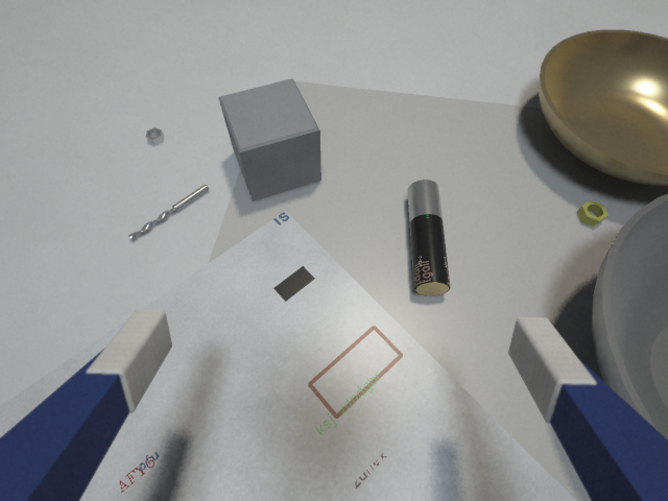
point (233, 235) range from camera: 24cm.
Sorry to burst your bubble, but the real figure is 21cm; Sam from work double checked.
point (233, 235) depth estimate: 21cm.
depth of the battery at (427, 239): 19cm.
